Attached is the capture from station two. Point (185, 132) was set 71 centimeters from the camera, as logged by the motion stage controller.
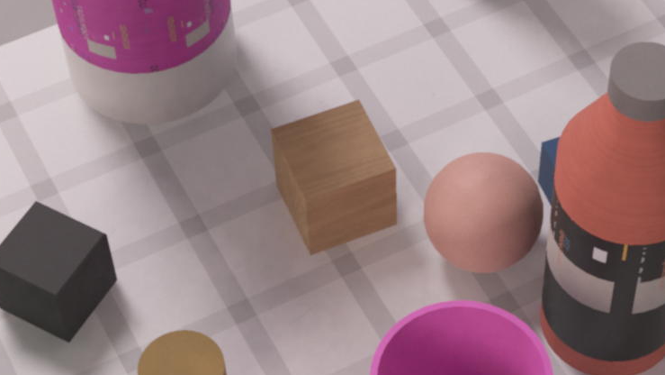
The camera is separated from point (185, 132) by 71 centimeters.
